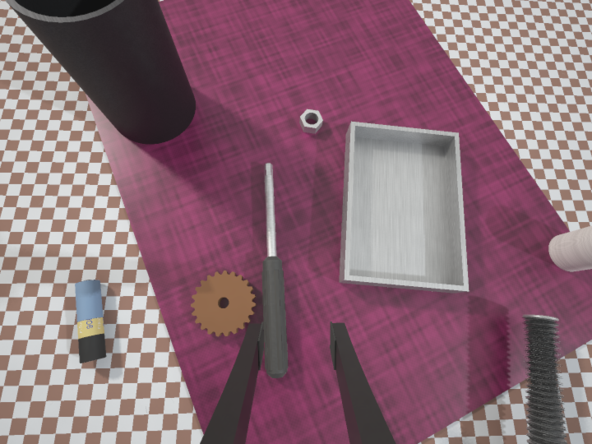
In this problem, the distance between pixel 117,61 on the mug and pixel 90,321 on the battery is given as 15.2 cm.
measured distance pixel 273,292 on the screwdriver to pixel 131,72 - 15.2 cm.
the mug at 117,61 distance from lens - 17 cm.
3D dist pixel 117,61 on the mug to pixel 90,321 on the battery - 15.2 cm.
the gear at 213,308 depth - 20.7 cm.
